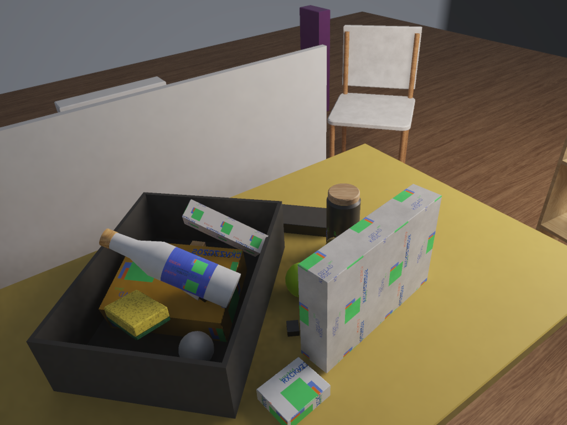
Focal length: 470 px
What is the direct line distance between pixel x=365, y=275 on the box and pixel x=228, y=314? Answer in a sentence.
A straight line from pixel x=365, y=275 on the box to pixel x=228, y=314 would be 9.9 inches long.
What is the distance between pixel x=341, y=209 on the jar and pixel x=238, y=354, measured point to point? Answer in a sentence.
In the real scene, pixel x=341, y=209 on the jar and pixel x=238, y=354 are separated by 13.5 inches, point to point.
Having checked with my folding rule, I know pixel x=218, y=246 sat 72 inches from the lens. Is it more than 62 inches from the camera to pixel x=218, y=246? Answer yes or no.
Yes.
